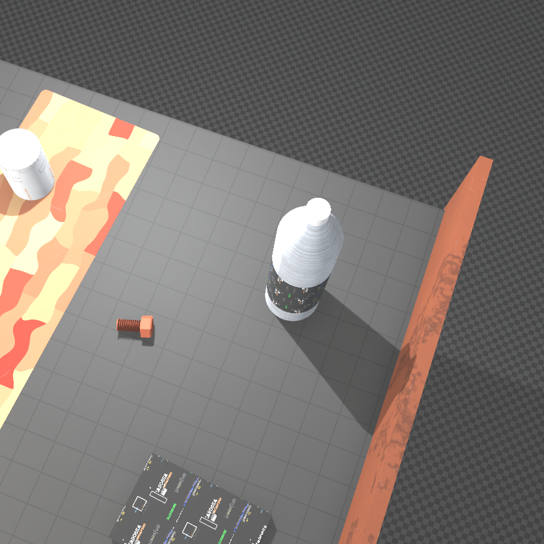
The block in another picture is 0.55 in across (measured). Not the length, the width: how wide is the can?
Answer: ~2.8 in
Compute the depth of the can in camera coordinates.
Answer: ~43.1 in
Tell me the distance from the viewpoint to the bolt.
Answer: ~43.7 in
